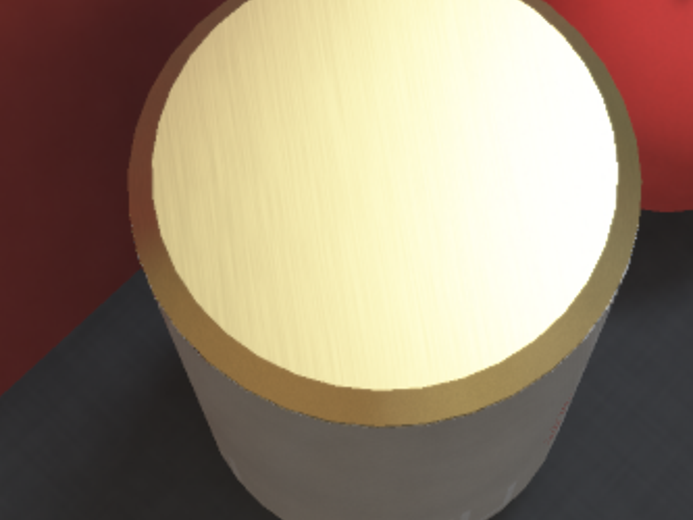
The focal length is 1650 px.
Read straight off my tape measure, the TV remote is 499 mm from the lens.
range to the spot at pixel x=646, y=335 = 338 mm
